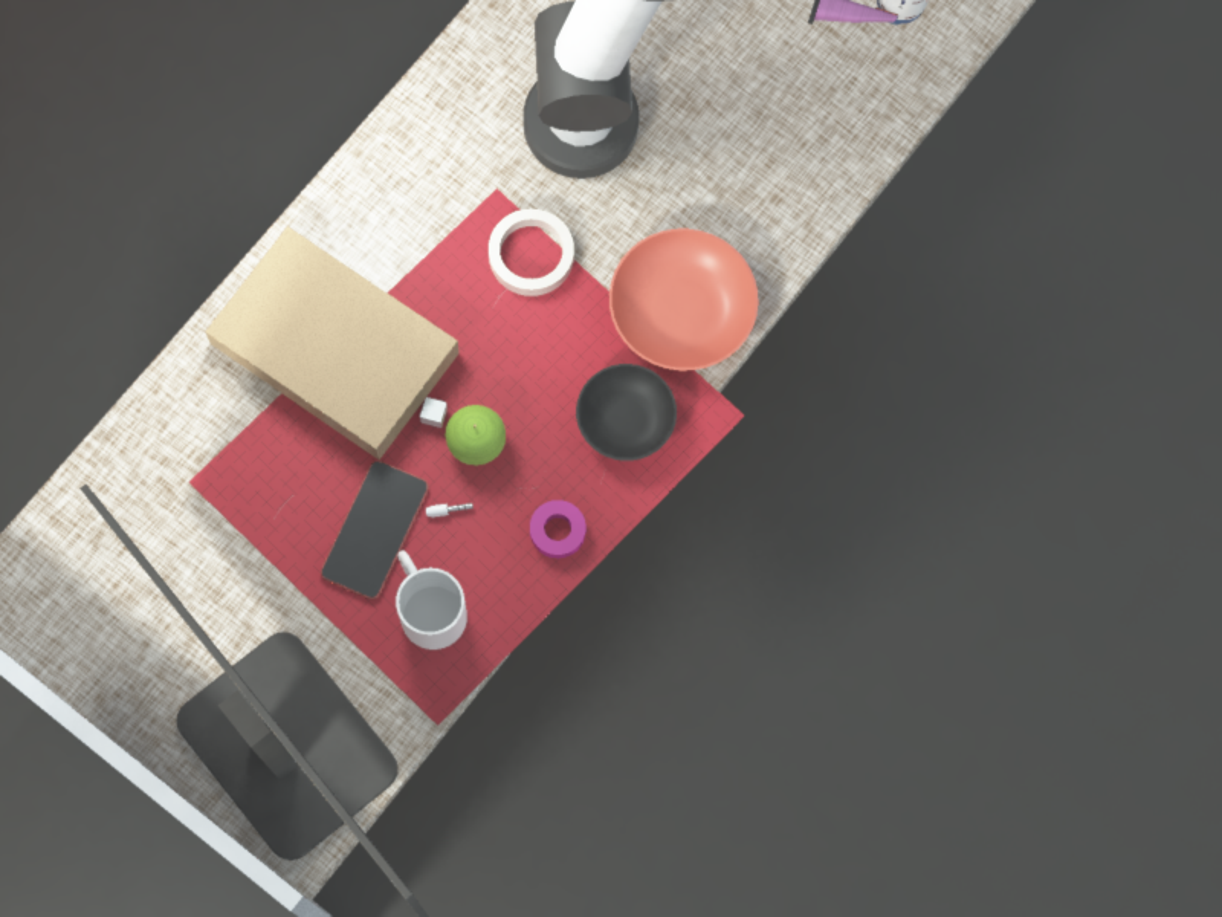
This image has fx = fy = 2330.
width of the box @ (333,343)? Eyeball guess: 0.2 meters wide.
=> The span of the box @ (333,343) from edge to edge is 0.17 meters.
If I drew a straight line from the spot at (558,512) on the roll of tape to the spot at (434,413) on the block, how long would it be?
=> A straight line from the spot at (558,512) on the roll of tape to the spot at (434,413) on the block would be 0.19 meters long.
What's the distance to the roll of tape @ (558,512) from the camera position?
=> The depth at the roll of tape @ (558,512) is 2.68 meters.
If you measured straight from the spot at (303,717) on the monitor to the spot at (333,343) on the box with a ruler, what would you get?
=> Measured in 3D, the distance from the spot at (303,717) on the monitor to the spot at (333,343) on the box is 0.43 meters.
